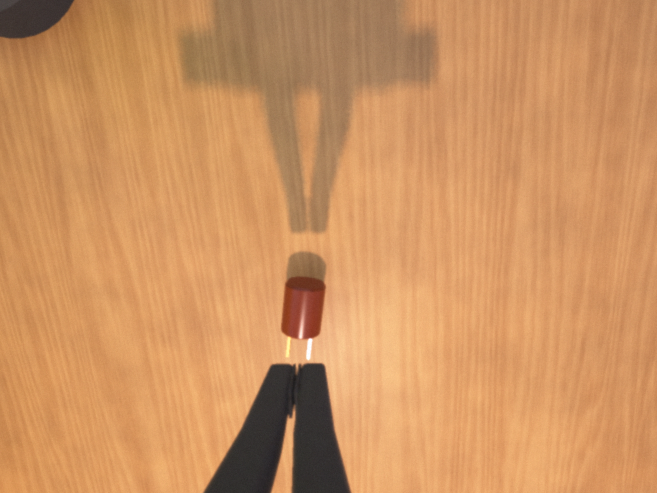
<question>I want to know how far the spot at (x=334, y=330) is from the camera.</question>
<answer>0.171 meters</answer>
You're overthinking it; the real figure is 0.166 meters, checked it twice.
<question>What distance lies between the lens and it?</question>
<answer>0.166 meters</answer>
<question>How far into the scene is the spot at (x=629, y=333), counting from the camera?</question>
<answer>0.168 meters</answer>
